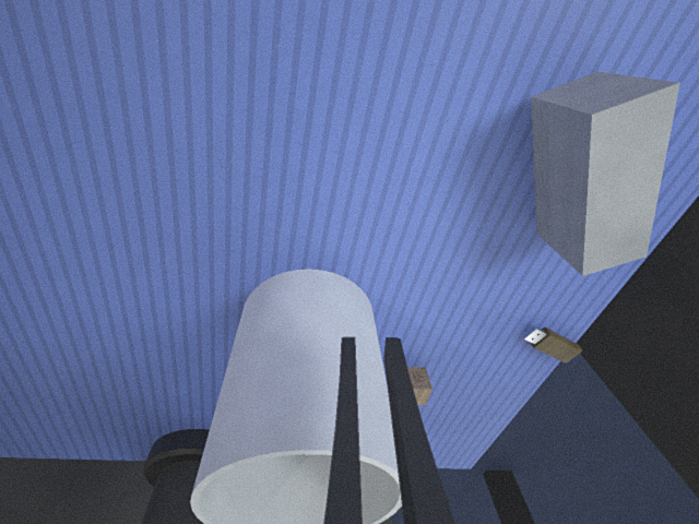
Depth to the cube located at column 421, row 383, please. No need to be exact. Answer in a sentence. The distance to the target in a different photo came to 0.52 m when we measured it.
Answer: The distance between the lens and the cube located at column 421, row 383 is 0.26 m.
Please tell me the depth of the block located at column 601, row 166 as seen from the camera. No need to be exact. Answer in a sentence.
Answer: The camera depth at the block located at column 601, row 166 is 0.14 m.
